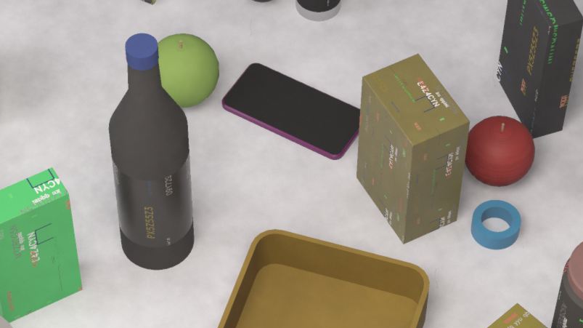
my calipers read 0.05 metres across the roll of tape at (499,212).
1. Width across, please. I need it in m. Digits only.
0.05
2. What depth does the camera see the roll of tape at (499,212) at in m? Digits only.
2.02
